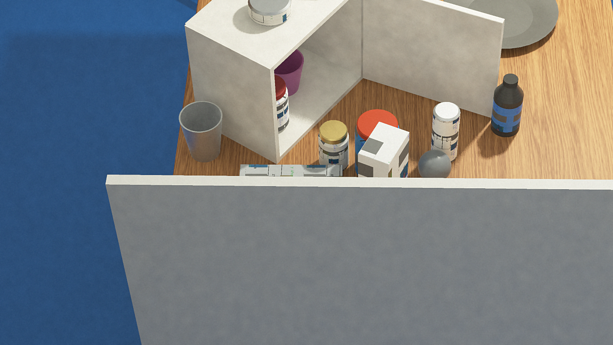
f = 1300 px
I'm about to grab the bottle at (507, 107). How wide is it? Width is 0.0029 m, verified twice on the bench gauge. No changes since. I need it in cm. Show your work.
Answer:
0.0029 m can't be right, so I'll go by the picture.
Distance from the camera ~ 262.9 cm
Endpoints: (493, 103), (521, 107)
Apparent size = sqrt((521 - 493)**2 + (107 - 103)**2) = 28 px
True size = distance from the camera * apparent size / focal length = 262.9 * 28 / 1300 = 5.7 cm
